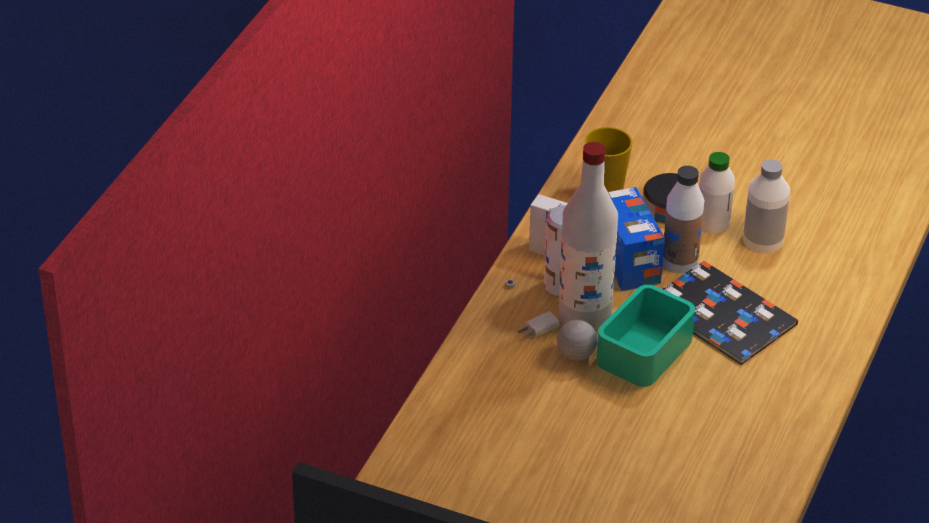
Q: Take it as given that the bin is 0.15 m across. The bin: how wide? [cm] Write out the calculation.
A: Real size = 15.0 cm, as given
There's nothing to calculate: the width is 15.0 cm.
